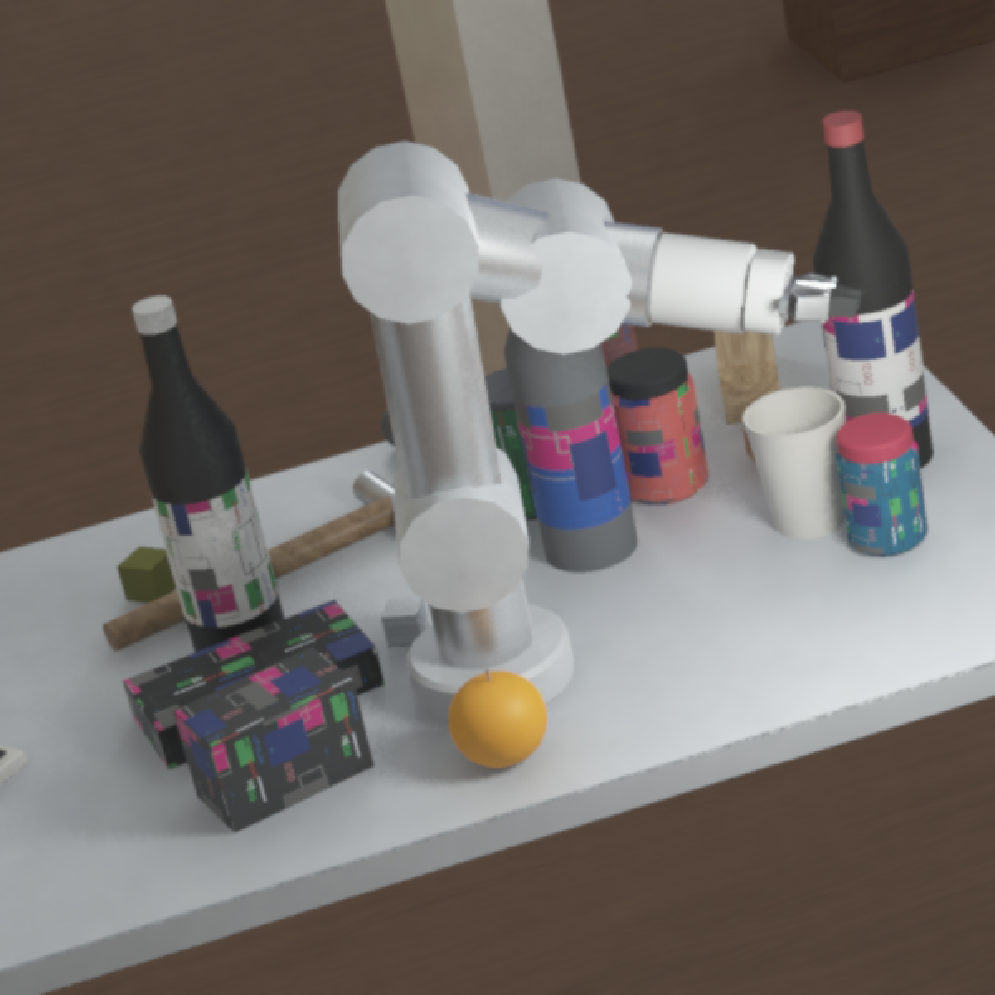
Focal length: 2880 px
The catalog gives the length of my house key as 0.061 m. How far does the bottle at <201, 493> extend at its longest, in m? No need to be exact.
0.3 m.
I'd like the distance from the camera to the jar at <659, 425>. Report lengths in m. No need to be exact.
2.3 m.
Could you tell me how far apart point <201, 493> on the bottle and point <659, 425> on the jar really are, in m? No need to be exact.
0.4 m.
